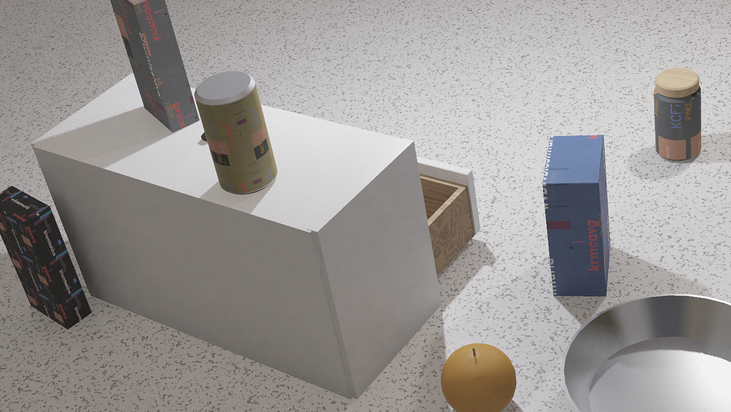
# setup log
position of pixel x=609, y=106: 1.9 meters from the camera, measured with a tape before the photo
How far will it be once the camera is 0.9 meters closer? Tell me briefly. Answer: It works out to 1 meter.
